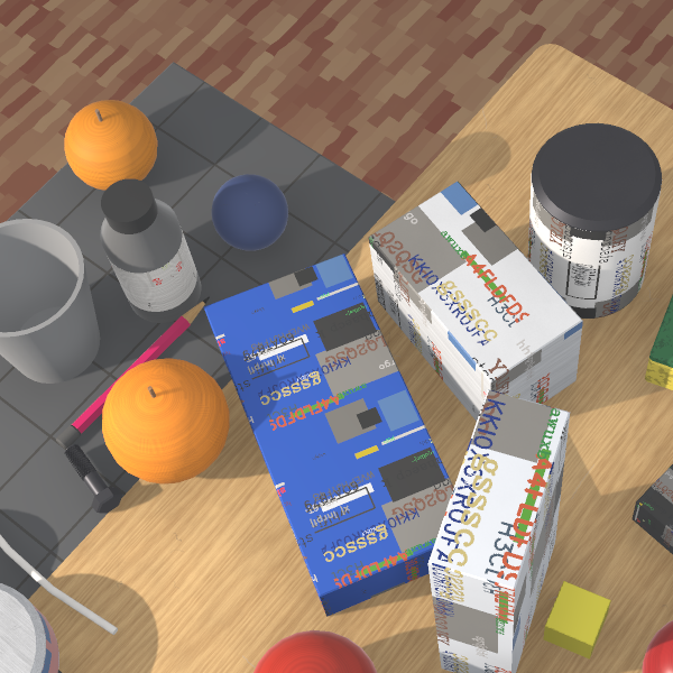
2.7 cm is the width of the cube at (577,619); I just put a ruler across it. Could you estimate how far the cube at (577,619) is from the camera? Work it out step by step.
Physical size = 2.7 cm (as stated)
Edges: (552, 610), (600, 629)
Size in pixels = √((600 − 552)² + (629 − 610)²) = 52 px
Focal length ≈ 1390 px
Distance = focal length × physical size ÷ size in pixels = 1390 × 2.7 ÷ 52 = 72.2 cm
